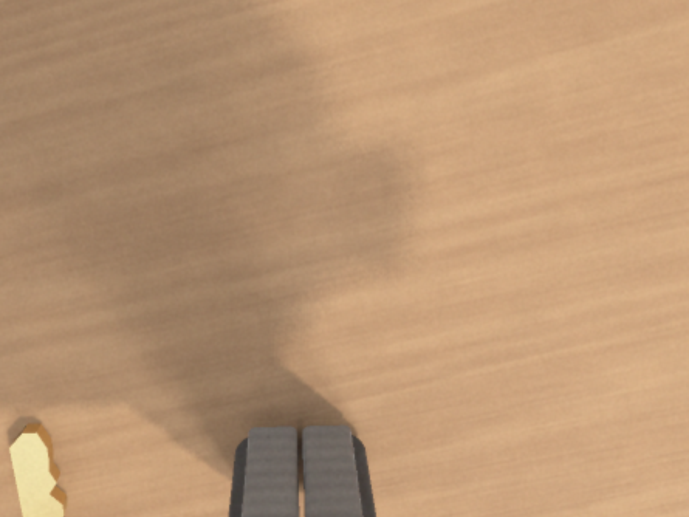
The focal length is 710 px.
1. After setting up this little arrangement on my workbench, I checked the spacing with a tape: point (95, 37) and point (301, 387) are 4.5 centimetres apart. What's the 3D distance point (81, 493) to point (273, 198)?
Straight line: 4.7 centimetres.
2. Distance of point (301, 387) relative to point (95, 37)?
4.5 centimetres
